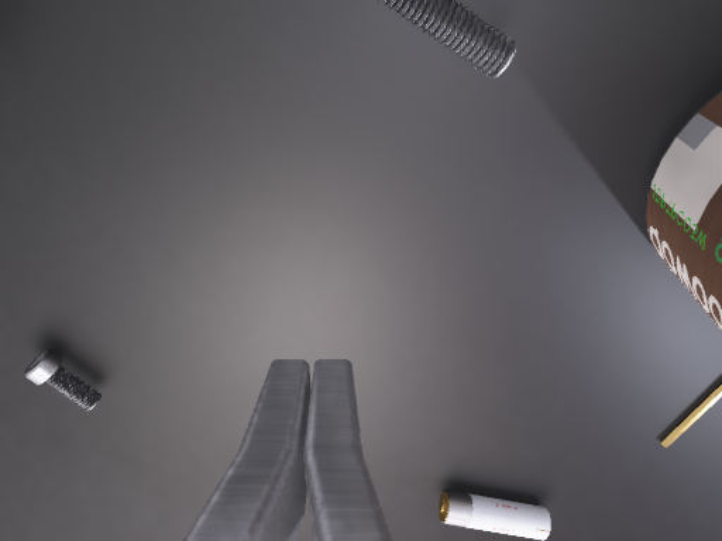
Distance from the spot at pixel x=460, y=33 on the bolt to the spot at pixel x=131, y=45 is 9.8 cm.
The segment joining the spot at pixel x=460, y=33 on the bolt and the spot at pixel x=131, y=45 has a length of 9.8 cm.
